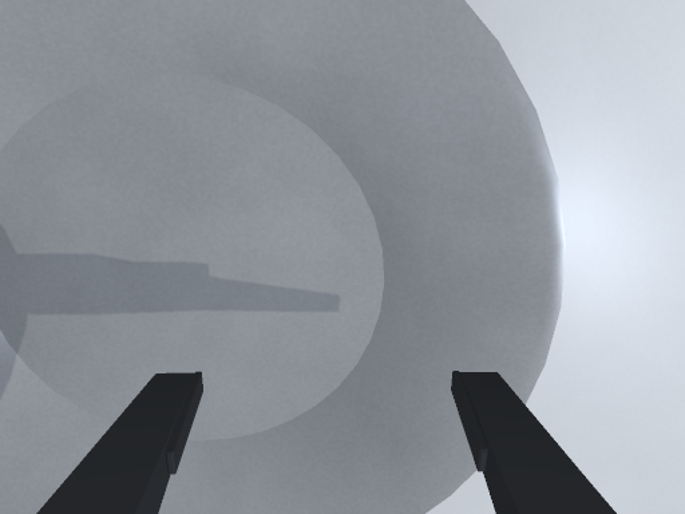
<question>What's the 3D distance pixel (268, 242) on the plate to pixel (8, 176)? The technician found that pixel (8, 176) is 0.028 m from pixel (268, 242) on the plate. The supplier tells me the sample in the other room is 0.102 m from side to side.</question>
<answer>0.028 m</answer>
